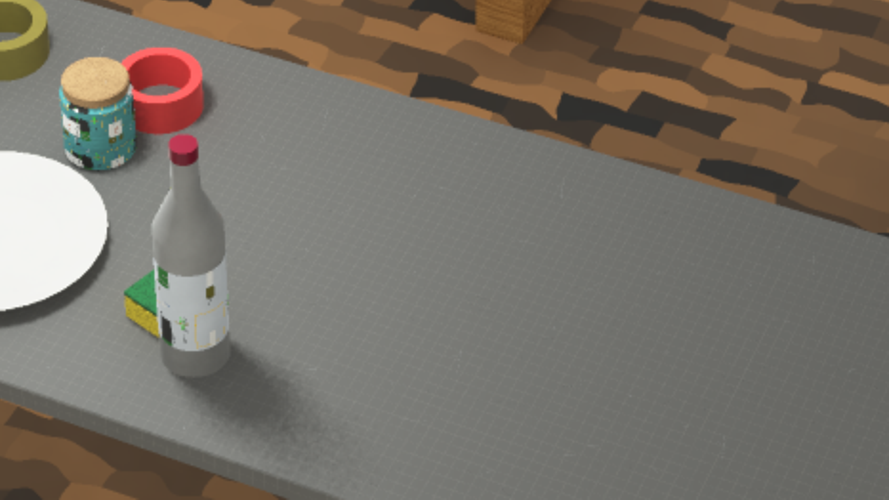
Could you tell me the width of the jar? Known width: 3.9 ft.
About 0.3 ft, going by the photo. Is 3.9 ft a typo?
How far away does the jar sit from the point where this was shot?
approx. 11.4 ft
